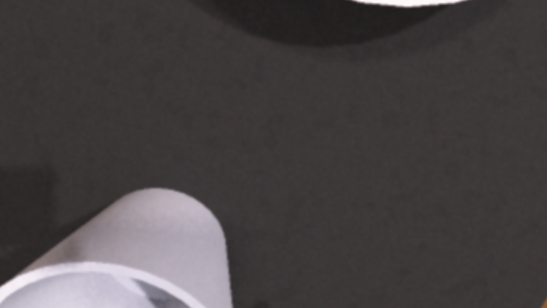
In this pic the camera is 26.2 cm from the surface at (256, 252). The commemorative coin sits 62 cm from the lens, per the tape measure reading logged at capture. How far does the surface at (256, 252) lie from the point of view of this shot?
26.2 cm.

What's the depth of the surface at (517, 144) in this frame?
23.9 cm from the camera.

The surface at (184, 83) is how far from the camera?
It's 23.2 cm away.

